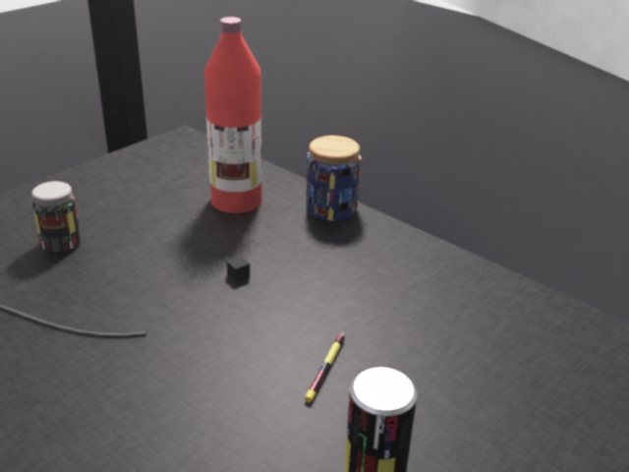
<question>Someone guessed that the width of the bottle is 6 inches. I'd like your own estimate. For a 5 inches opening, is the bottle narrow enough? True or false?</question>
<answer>True</answer>
